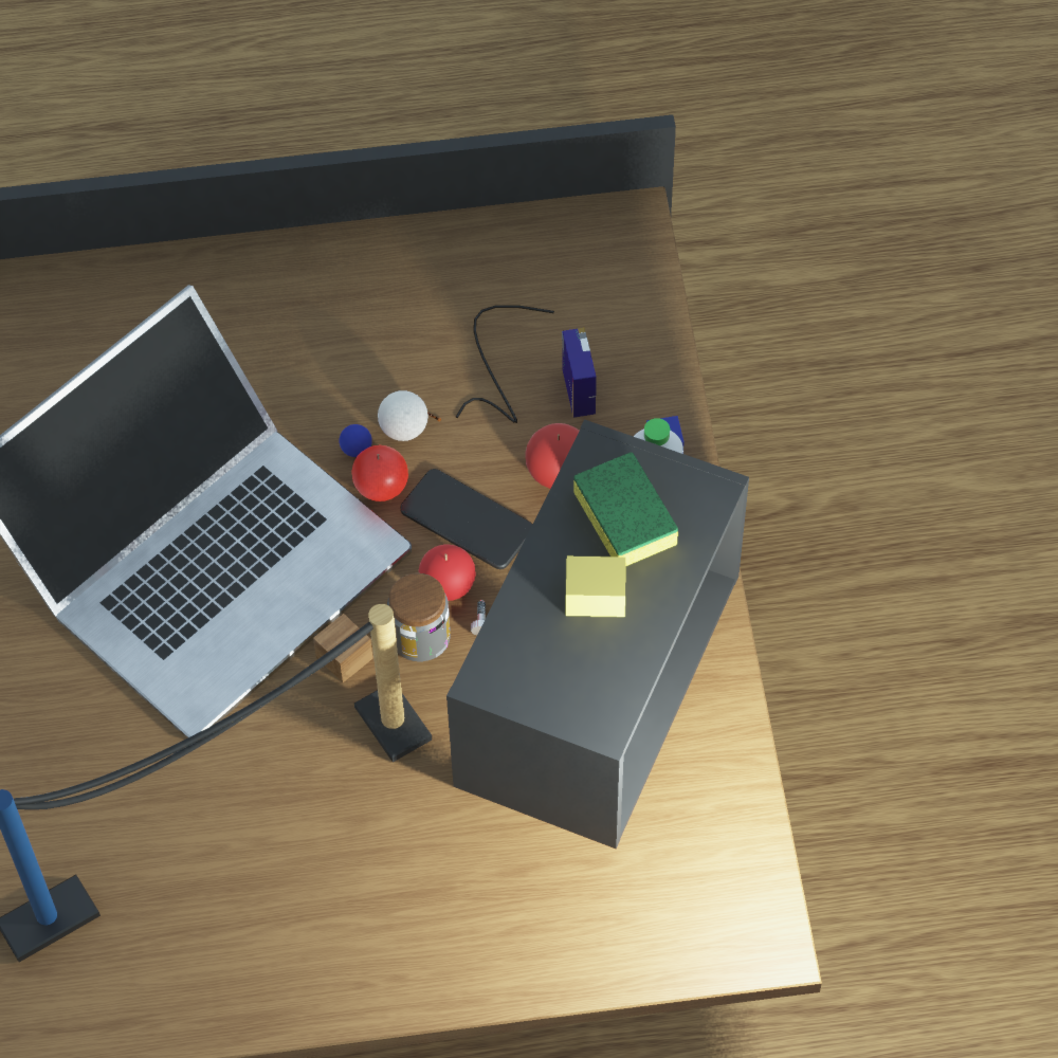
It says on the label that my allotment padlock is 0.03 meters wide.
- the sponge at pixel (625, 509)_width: 0.08 meters
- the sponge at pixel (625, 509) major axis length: 0.12 meters
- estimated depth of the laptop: 3.33 meters
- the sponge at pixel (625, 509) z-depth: 3.05 meters
